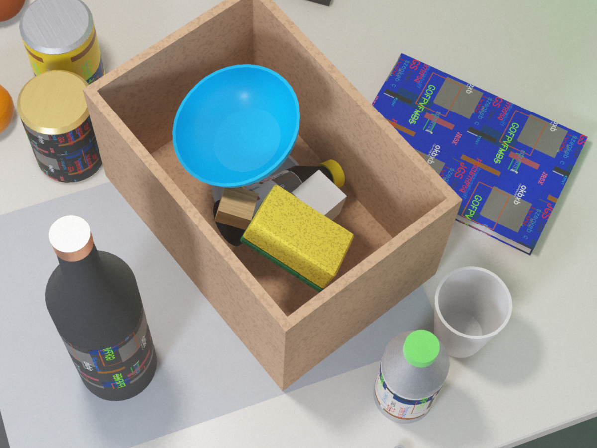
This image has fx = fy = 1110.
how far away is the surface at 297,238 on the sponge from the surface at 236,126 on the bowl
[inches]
About 6 inches
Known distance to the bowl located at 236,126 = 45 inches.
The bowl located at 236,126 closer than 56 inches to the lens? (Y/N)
Y
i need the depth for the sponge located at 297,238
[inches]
About 42 inches
